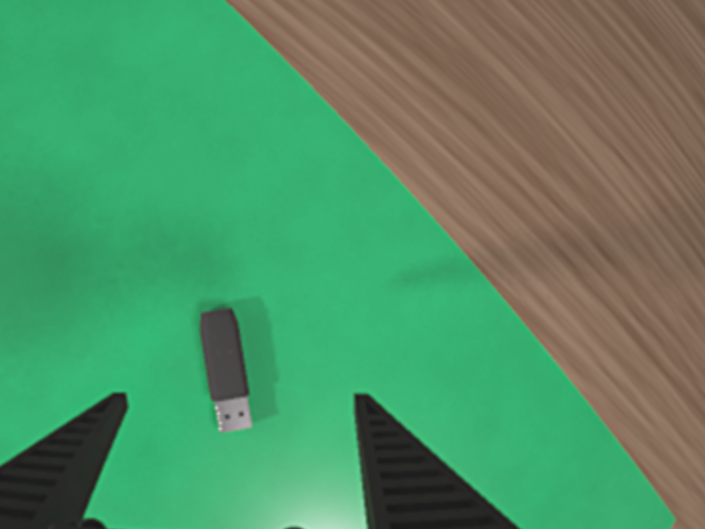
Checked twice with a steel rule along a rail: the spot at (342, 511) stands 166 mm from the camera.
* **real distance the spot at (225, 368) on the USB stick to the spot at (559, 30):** 185 mm.
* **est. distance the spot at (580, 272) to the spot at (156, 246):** 148 mm.
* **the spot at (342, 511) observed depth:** 166 mm.
